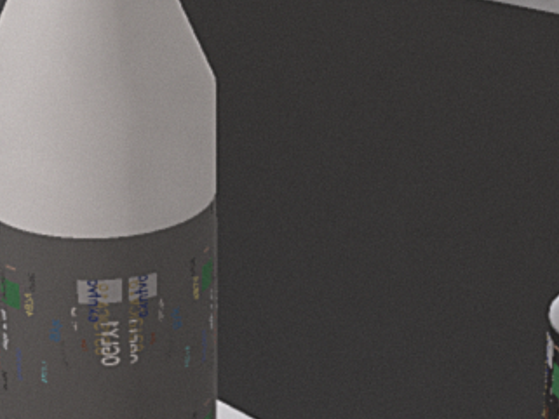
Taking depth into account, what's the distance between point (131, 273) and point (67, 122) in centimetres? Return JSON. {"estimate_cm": 5.3}
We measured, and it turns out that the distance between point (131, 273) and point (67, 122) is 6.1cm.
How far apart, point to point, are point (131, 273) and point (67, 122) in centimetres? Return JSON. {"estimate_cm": 6.1}
